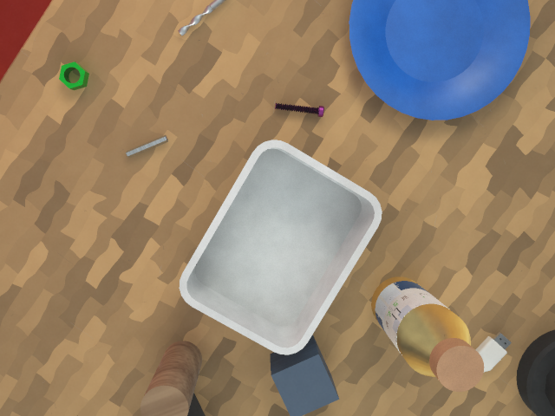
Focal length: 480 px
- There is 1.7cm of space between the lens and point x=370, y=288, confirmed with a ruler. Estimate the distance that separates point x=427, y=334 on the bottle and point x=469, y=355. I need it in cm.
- 3.2cm.
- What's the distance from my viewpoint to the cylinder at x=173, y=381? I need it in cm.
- 35.4cm.
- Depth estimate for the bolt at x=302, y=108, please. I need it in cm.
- 40.6cm.
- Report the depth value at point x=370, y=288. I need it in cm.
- Roughly 43.1cm. The 1.7cm figure must have the wrong number or unit.
